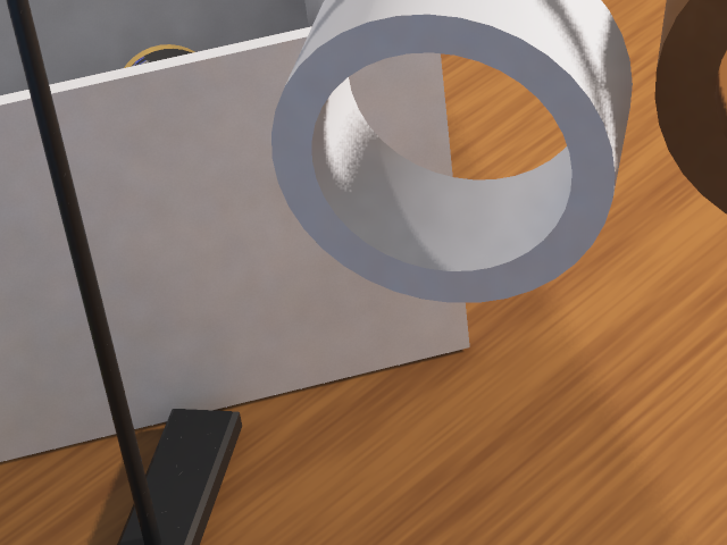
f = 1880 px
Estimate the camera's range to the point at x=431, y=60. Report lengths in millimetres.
It's about 739 mm away.

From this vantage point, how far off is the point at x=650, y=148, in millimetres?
939 mm.

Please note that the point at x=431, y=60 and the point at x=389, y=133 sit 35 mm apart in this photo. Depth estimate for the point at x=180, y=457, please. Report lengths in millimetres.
That's 775 mm.

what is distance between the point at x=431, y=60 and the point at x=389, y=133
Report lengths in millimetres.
I'll go with the given 35 mm.

